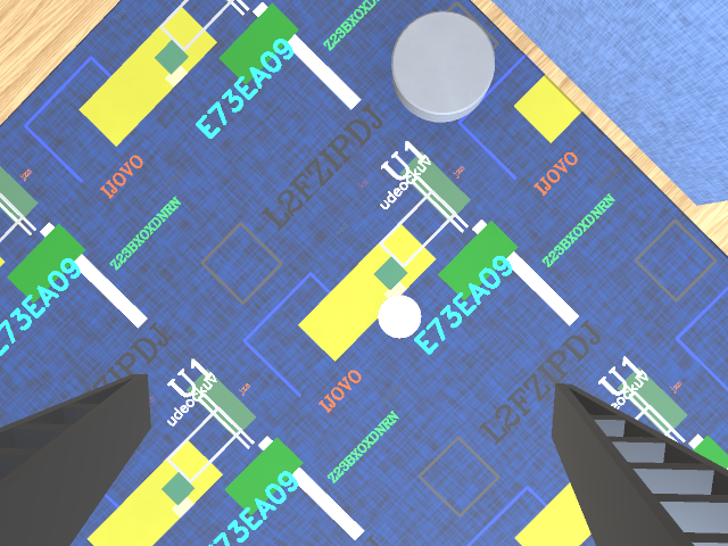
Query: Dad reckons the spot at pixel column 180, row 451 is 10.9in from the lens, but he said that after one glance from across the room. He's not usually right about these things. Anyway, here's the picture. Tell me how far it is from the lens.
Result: approx. 16.2in
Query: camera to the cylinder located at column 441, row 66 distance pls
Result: approx. 14.7in
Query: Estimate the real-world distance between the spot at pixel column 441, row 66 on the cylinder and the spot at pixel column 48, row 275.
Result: approx. 10.4in
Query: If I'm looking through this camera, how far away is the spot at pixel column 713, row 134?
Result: approx. 40.7in
